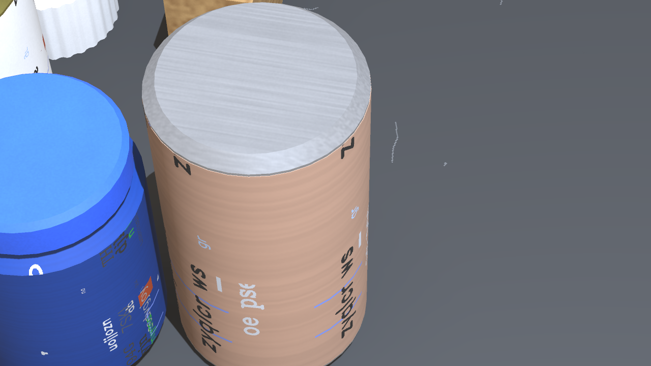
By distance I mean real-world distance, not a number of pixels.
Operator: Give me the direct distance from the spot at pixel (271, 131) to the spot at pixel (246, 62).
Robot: 27 mm.
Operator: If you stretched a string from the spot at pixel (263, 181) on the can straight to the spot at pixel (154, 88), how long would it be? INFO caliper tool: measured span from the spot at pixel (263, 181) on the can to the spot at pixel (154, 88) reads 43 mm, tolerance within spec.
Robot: 43 mm.
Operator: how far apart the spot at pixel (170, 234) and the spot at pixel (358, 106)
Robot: 80 mm.
